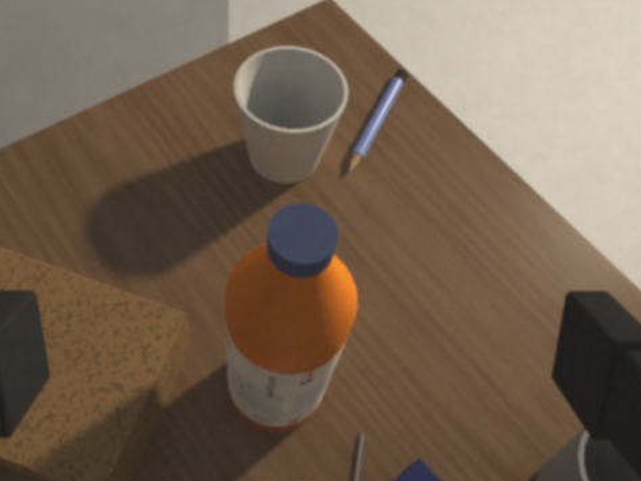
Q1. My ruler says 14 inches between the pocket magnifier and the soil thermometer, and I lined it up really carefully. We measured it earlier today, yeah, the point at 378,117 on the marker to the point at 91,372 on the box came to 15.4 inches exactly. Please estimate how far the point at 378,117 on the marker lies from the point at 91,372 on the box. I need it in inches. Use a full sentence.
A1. A straight line from the point at 378,117 on the marker to the point at 91,372 on the box would be 15.4 inches long.

